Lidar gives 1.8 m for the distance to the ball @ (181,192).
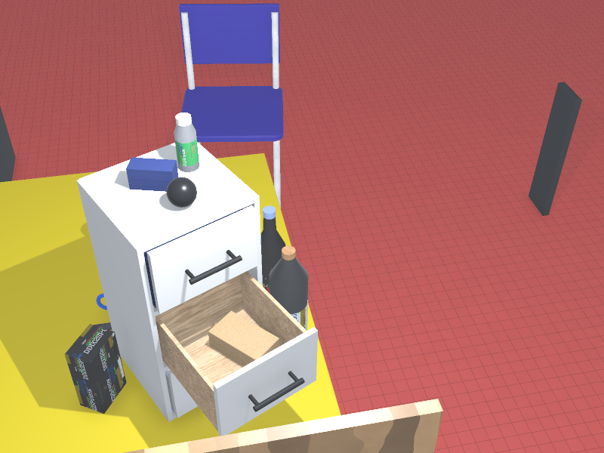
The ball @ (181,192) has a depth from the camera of 1.8 m.
